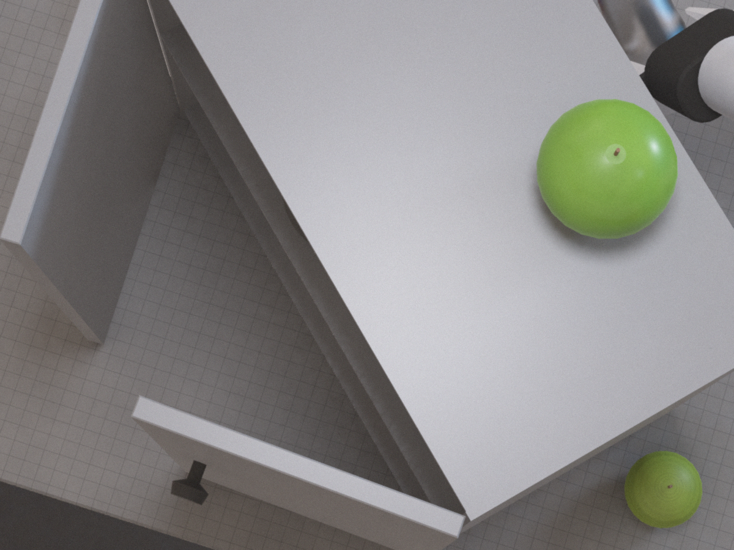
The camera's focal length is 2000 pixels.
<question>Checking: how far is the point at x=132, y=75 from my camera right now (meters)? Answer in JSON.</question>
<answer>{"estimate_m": 1.44}</answer>
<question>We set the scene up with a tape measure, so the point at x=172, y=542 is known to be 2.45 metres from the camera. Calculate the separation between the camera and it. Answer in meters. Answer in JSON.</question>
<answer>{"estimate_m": 2.45}</answer>
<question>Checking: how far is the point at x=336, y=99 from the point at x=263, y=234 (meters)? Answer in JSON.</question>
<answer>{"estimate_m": 0.45}</answer>
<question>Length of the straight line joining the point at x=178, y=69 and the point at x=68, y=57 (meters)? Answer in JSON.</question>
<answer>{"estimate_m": 0.34}</answer>
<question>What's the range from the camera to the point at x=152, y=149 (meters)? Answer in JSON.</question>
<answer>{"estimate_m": 1.62}</answer>
